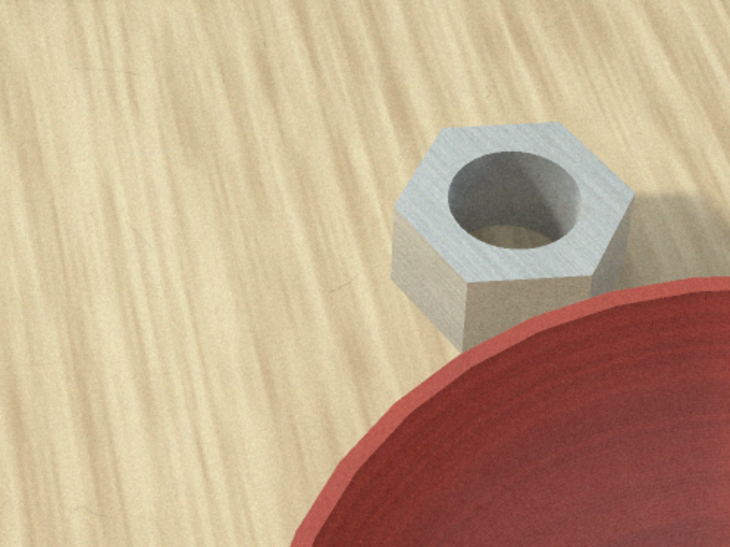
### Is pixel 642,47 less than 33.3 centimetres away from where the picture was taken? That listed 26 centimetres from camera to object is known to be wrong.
no

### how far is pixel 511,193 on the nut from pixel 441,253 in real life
3.2 centimetres

